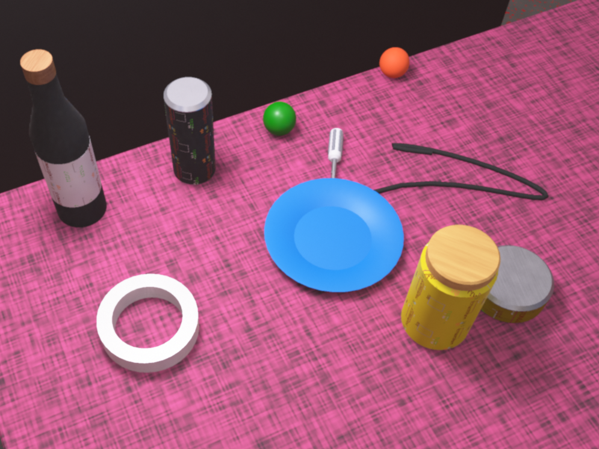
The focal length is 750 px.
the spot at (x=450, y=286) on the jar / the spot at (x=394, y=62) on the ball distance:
413 mm.
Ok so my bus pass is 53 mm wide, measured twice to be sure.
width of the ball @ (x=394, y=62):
39 mm.
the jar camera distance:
699 mm.
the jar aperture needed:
71 mm.
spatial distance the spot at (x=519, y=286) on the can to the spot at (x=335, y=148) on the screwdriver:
280 mm.
